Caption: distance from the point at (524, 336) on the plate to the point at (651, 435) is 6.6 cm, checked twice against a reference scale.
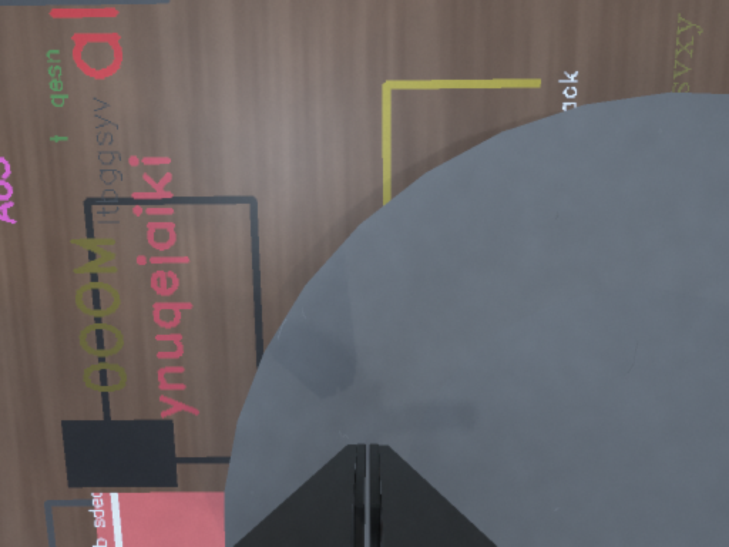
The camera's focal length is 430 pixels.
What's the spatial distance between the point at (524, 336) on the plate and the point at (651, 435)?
6.6 cm
